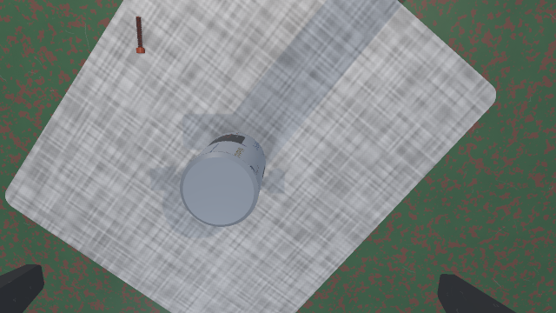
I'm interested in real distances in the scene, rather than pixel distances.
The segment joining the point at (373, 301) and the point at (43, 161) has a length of 46 centimetres.
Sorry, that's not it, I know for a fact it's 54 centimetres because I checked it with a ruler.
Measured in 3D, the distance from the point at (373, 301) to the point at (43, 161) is 54 centimetres.
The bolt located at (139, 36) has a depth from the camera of 45 centimetres.
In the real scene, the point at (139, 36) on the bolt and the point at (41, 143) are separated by 22 centimetres, point to point.
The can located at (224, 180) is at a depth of 37 centimetres.
